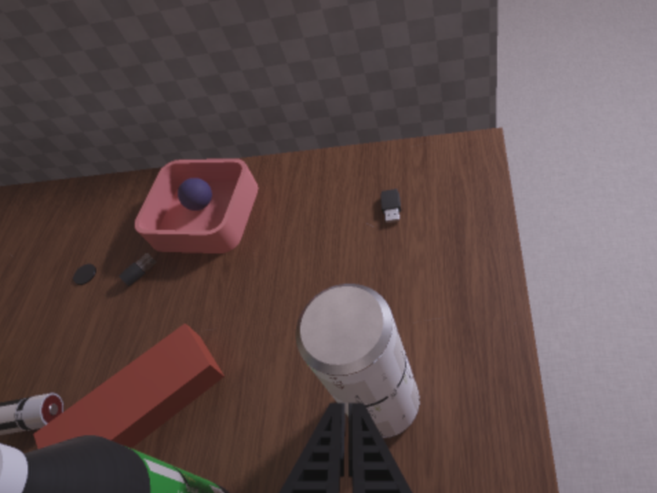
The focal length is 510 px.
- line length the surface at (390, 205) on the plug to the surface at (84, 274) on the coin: 12.2 inches
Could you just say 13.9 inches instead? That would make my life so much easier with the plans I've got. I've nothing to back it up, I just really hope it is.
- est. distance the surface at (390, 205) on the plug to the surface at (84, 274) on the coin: 12.2 inches
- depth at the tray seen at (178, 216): 21.1 inches
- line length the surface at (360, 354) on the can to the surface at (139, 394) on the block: 8.8 inches
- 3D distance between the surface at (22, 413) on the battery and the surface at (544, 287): 45 inches
